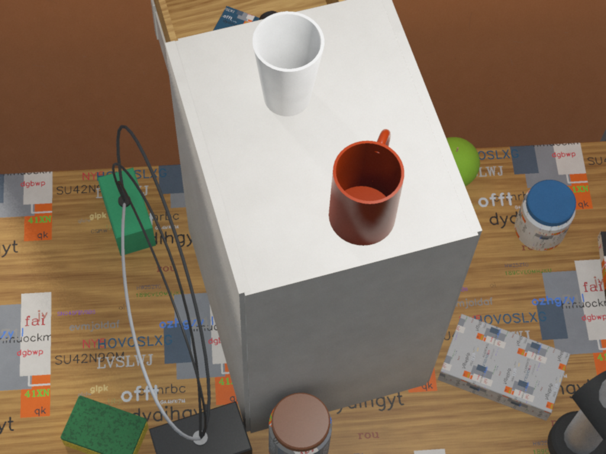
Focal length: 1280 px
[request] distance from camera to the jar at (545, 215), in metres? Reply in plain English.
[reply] The depth of the jar at (545, 215) is 1.8 m.
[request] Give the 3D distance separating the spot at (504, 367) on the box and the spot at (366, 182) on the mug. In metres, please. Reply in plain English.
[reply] The distance from the spot at (504, 367) on the box to the spot at (366, 182) on the mug is 0.52 m.
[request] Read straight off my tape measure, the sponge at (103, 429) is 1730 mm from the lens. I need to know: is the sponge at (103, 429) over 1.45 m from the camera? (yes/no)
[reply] yes
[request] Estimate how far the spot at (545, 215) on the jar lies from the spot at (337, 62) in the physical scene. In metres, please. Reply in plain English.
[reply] Straight-line distance, the spot at (545, 215) on the jar to the spot at (337, 62): 0.51 m.
